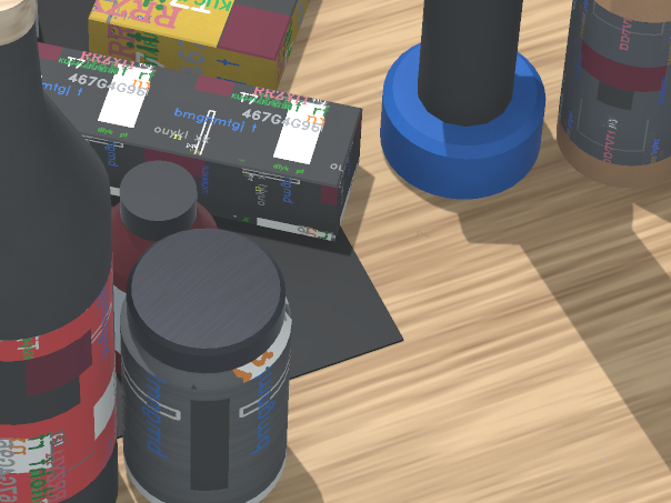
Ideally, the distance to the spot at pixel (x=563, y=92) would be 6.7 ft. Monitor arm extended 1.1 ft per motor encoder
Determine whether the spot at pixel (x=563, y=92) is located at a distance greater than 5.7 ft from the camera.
No

